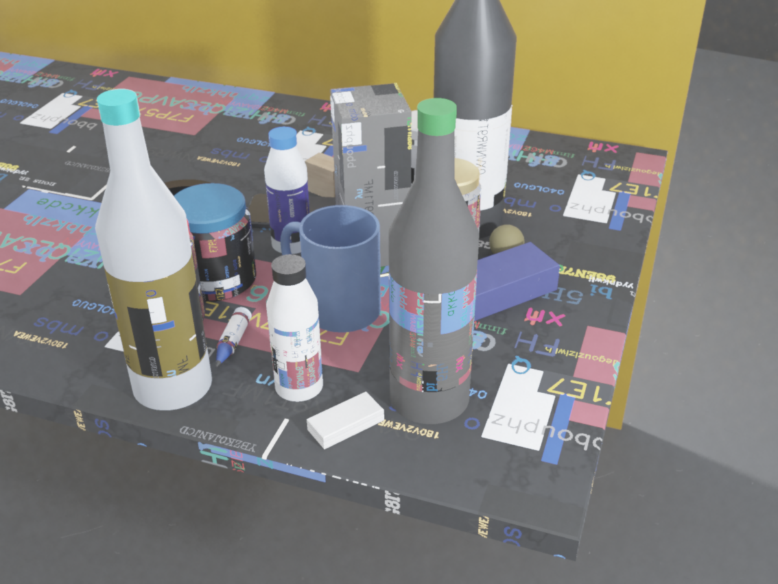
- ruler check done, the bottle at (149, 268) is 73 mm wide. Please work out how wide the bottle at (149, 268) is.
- 73 mm
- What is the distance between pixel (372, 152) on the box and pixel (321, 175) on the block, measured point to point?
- Around 206 mm
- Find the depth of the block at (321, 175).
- Around 1175 mm
